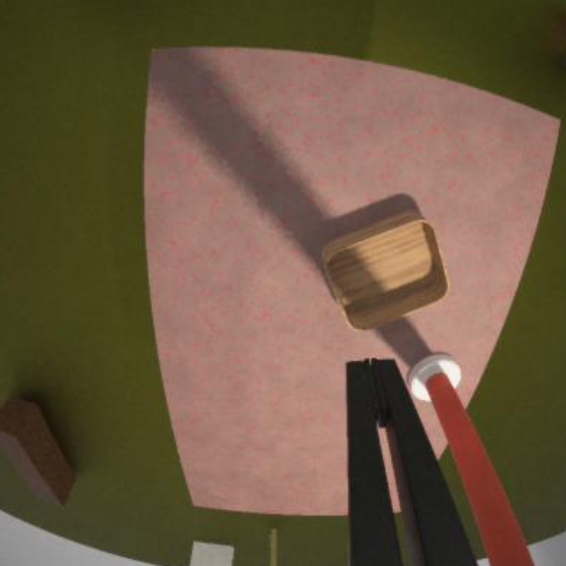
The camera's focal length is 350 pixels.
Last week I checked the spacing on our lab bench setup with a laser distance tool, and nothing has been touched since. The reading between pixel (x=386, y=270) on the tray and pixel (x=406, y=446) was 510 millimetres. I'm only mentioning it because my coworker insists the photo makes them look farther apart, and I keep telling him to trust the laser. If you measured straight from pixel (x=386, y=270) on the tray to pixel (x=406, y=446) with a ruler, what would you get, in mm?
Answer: 510 millimetres
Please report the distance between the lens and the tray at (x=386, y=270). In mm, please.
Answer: About 596 millimetres
